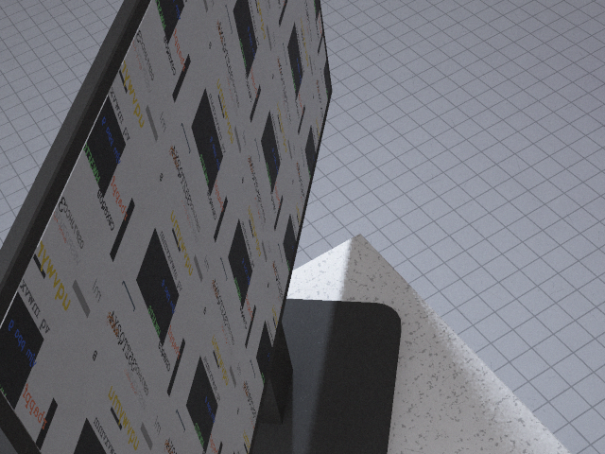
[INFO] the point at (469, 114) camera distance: 210.5cm
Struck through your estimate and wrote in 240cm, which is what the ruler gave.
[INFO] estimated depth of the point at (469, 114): 240cm
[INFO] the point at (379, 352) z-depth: 96.6cm
